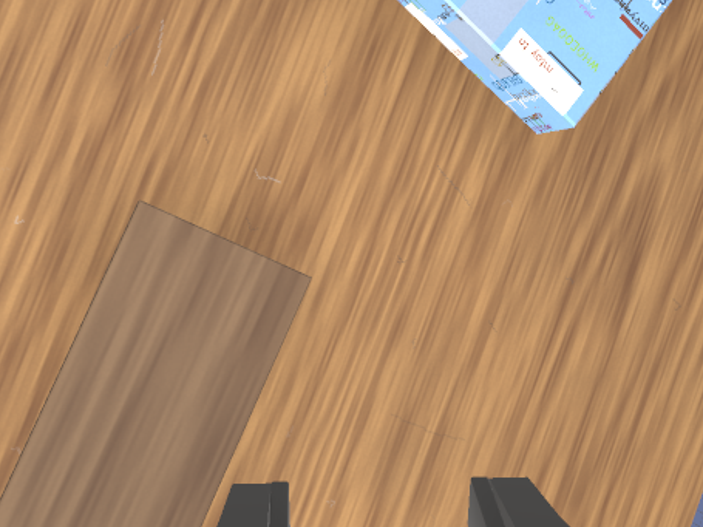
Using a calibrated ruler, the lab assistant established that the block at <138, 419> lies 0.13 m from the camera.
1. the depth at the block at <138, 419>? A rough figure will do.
0.13 m.
